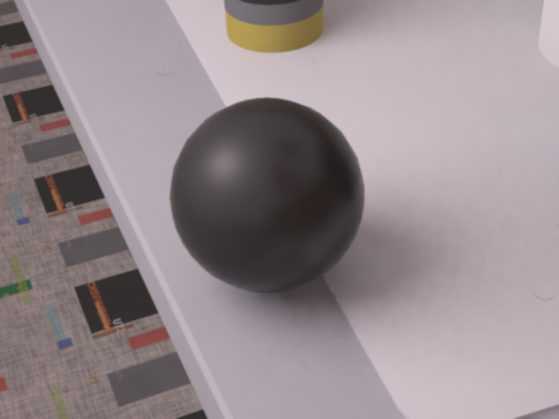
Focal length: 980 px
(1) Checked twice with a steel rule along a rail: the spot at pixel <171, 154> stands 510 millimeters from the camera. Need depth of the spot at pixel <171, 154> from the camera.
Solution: 510 millimeters
